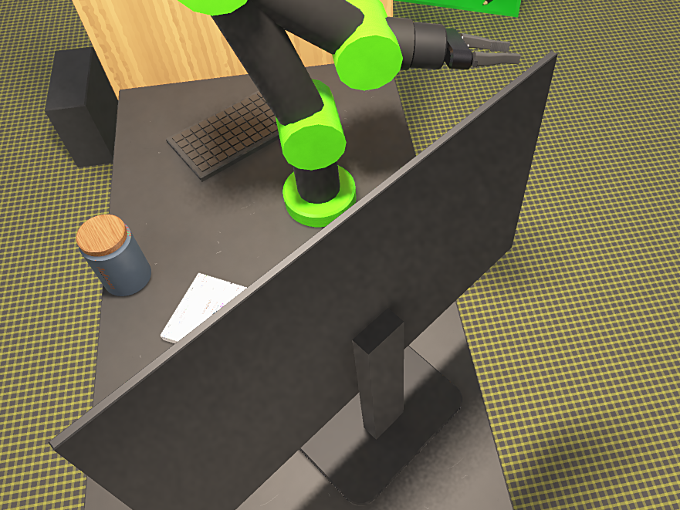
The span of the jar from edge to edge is 7.6 cm.
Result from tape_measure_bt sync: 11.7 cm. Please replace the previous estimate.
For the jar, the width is 11.7 cm.
